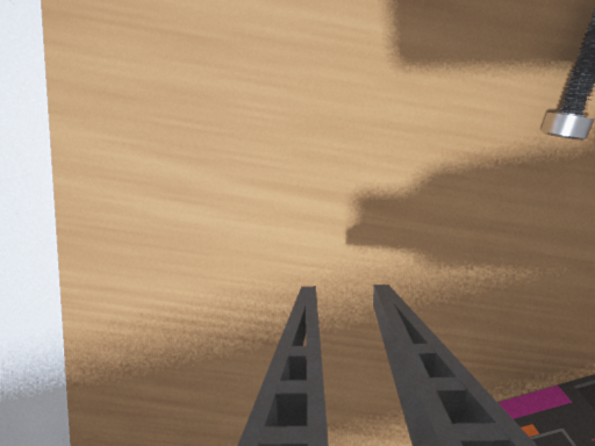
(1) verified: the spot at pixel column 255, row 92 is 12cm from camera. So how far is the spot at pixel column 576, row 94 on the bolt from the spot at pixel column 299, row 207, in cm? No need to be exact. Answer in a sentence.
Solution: It comes to 9cm.
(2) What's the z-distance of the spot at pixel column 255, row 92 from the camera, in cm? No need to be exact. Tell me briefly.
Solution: 12cm.
